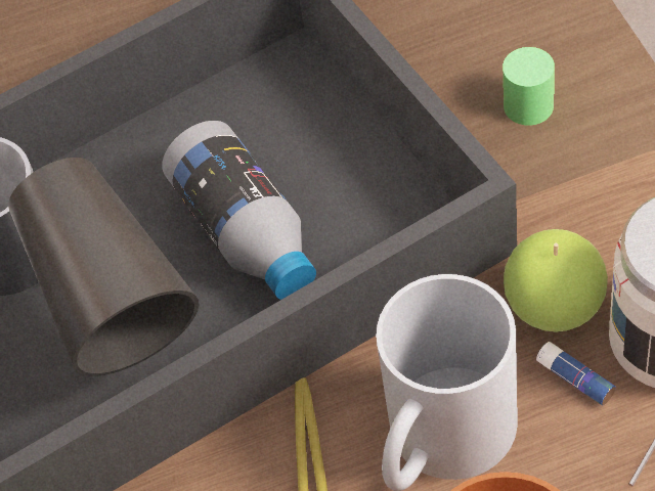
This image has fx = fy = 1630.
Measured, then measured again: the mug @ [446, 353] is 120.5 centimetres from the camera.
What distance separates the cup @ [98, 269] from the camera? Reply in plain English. 112.9 centimetres from the camera.
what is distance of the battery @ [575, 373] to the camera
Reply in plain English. Depth: 119.6 centimetres.
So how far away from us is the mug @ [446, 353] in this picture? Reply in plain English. 120.5 centimetres from the camera.
